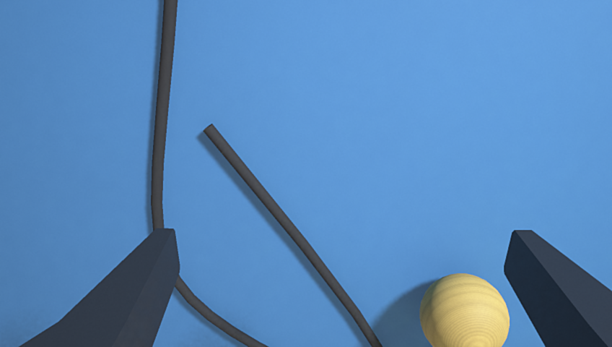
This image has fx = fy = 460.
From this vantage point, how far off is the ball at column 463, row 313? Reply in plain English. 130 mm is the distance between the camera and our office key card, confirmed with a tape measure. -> The z-distance from the camera to the ball at column 463, row 313 is 214 mm.
